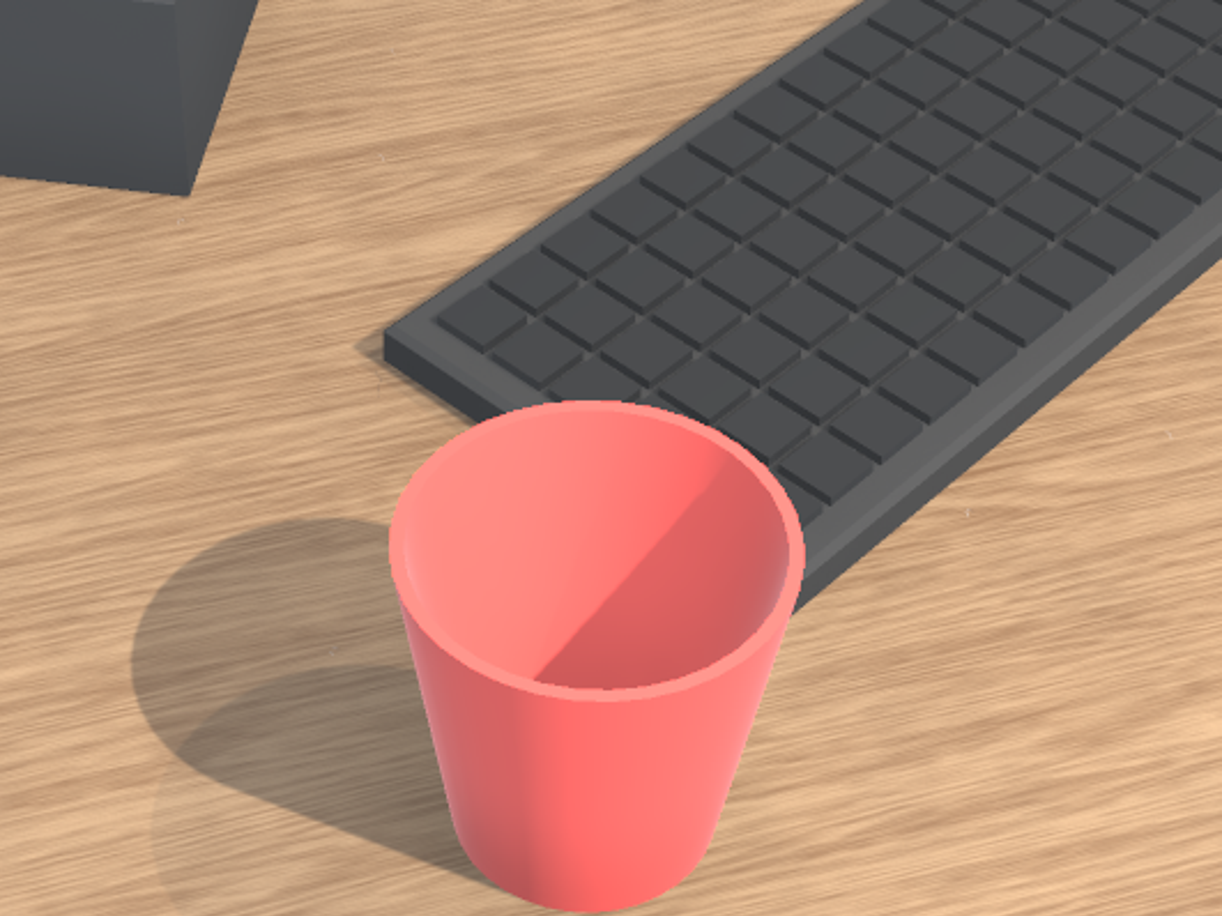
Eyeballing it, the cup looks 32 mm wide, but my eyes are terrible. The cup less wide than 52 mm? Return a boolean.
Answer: false
